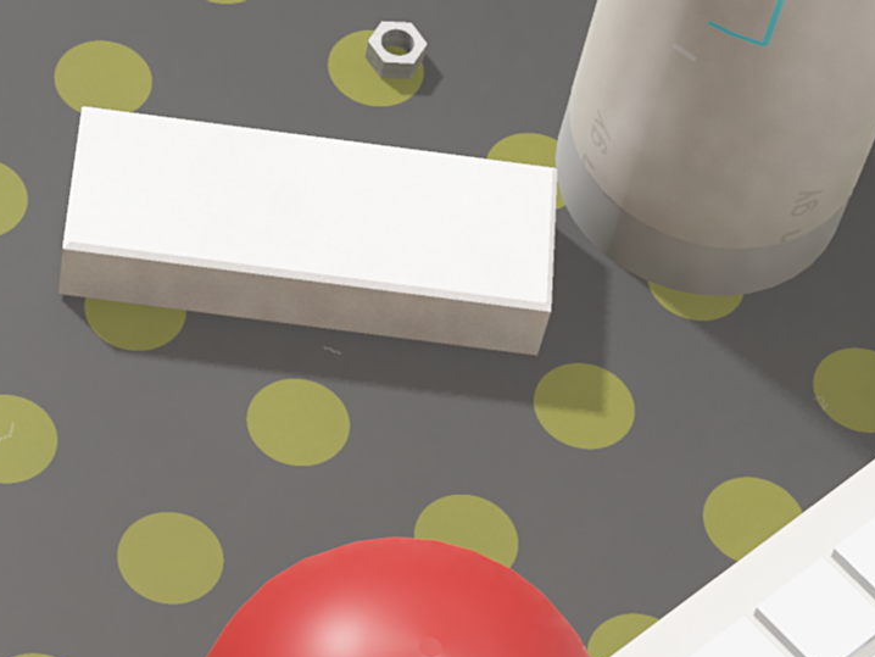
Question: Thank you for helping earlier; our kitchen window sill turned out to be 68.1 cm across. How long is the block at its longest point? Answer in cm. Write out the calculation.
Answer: Distance ≈ 63.0 cm
Edges: (70, 200), (552, 262)
Size in pixels = √((552 - 70)² + (262 - 200)²) = 486 px
Focal length ≈ 3560 px
True size = distance × size in pixels / focal length = 63.0 × 486 / 3560 = 8.6 cm
